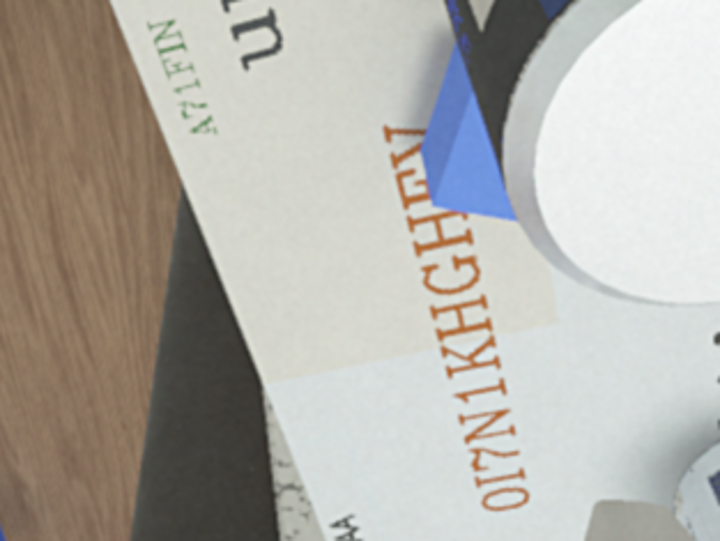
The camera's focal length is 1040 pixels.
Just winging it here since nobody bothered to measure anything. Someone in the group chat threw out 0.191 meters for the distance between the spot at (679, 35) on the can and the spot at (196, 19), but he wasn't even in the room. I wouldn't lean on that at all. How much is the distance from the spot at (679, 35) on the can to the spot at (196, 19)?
A string stretched from the spot at (679, 35) on the can to the spot at (196, 19) would measure 0.152 meters.

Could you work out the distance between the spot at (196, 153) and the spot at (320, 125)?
Straight-line distance, the spot at (196, 153) to the spot at (320, 125): 0.036 meters.

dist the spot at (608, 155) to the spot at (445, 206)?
A straight line from the spot at (608, 155) to the spot at (445, 206) would be 0.117 meters long.

